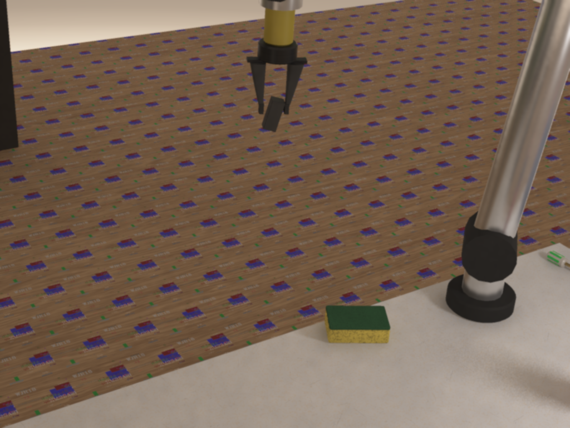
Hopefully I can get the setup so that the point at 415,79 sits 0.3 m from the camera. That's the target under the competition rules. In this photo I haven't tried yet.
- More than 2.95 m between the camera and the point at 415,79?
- Yep.
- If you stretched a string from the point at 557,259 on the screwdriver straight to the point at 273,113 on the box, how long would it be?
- 0.71 m.
